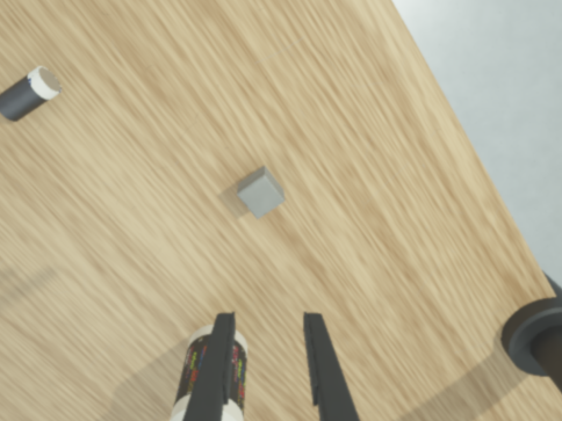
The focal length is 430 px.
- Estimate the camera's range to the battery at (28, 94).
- around 34.3 cm
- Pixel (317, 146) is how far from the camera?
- around 39.6 cm
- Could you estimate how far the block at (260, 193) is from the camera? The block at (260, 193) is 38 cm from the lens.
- 38 cm
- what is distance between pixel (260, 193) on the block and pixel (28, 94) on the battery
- around 21.3 cm
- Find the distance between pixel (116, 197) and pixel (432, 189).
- around 30.3 cm
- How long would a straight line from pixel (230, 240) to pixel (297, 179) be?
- around 9.3 cm
